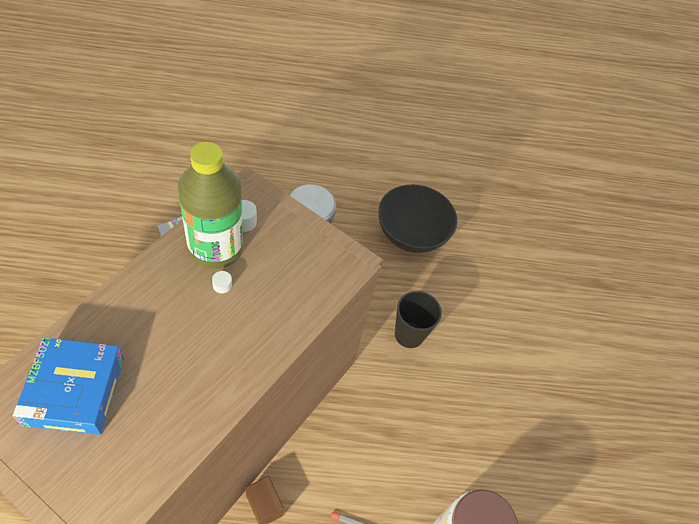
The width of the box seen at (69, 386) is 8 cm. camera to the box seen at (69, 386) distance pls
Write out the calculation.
Actual span = 8.0 cm (as stated)
Endpoints: (28, 373), (111, 398)
Apparent span = sqrt((111 - 28)^2 + (398 - 373)^2) = 87 px
Focal length ≈ 650 px
Depth = focal length * actual span / apparent span = 650 * 8.0 / 87 = 59.8 cm
